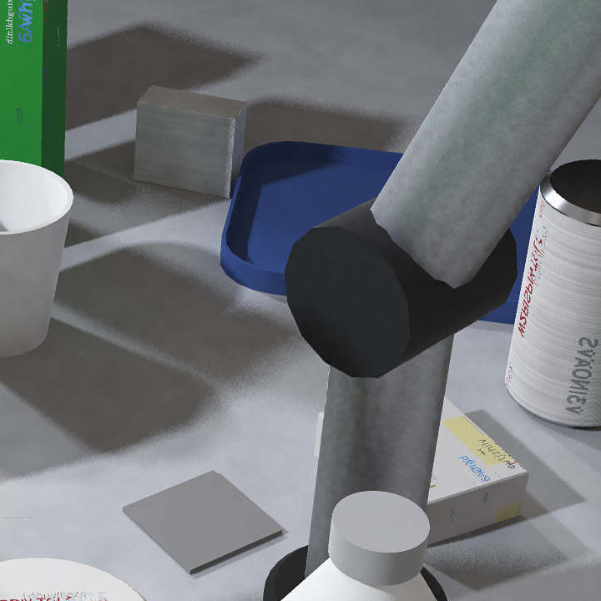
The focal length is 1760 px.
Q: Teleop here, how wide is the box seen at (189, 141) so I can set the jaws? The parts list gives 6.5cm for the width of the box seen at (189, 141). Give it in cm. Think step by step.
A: True size ≈ 6.5 cm (given)
There's nothing to calculate: the width is 6.5 cm.
